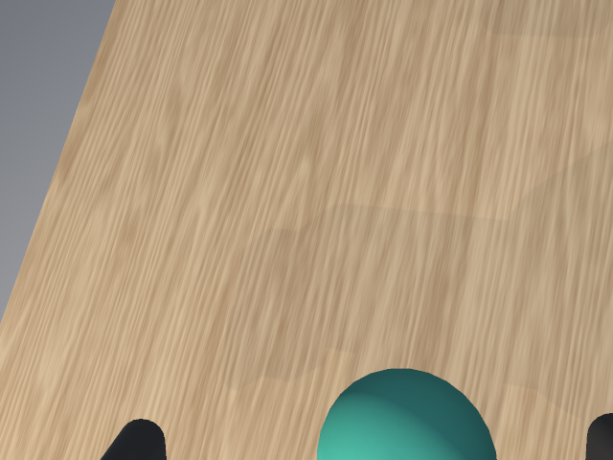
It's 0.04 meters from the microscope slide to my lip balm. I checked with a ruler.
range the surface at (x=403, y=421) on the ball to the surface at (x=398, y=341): 0.04 meters
